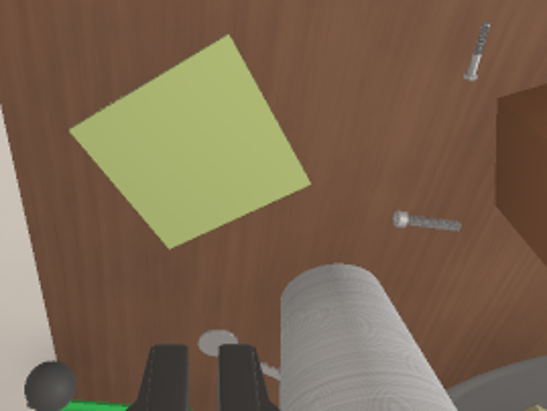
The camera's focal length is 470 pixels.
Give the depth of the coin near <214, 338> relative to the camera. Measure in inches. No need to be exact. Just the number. 11
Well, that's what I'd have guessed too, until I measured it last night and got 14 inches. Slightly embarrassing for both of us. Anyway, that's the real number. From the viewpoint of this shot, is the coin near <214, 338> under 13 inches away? no
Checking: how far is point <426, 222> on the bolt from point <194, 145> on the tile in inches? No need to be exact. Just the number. 6
